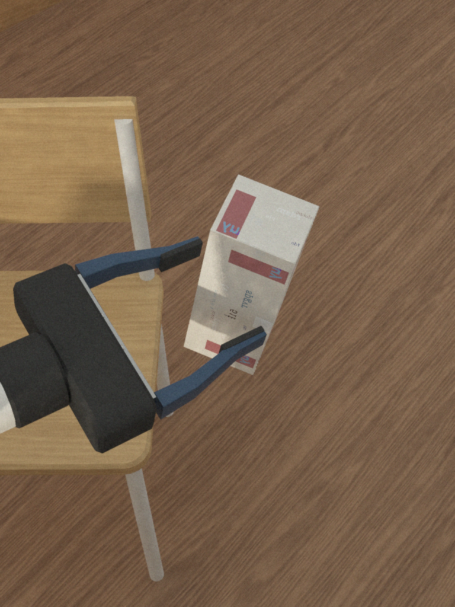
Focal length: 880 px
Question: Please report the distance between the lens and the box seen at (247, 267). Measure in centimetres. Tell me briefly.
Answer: Roughly 71.6 centimetres.

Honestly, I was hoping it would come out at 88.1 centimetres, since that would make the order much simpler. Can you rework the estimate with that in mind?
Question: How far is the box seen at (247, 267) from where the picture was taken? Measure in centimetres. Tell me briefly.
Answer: 71.6 centimetres from the camera.

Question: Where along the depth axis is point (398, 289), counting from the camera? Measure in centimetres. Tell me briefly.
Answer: Somewhere near 218.6 centimetres.

